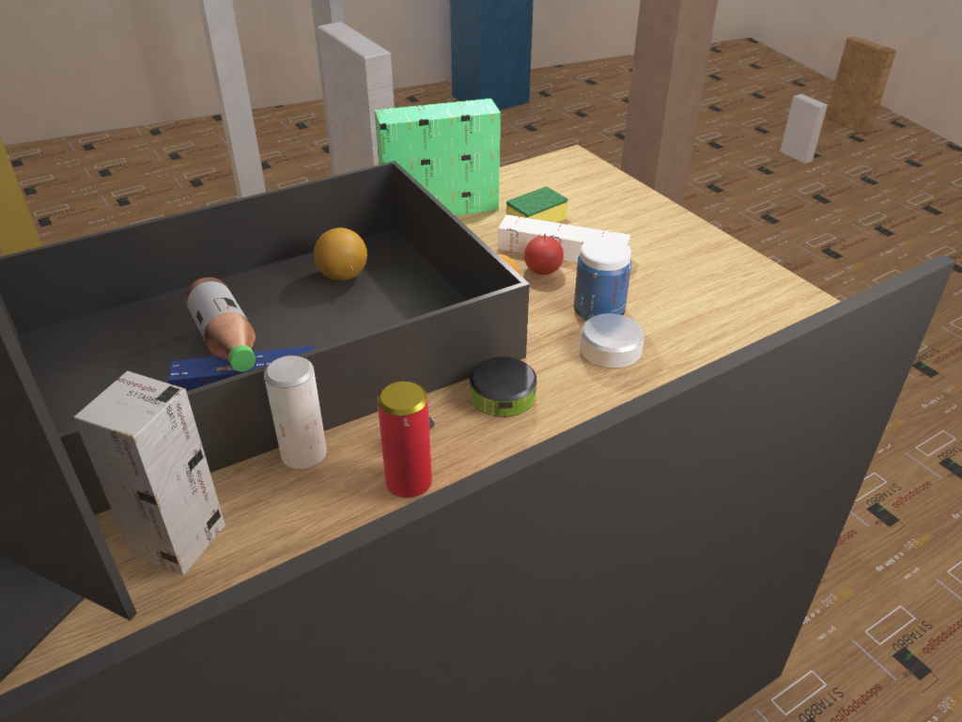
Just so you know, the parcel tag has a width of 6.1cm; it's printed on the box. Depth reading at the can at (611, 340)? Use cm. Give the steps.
Real size ~ 8.3 cm
Opposite edges: (579, 338), (642, 343)
Size in the image = sqrt((642 - 579)**2 + (343 - 338)**2) = 63 px
Focal length ~ 840 px
Depth = focal length * real size / size in the image = 840 * 8.3 / 63 = 110.7 cm
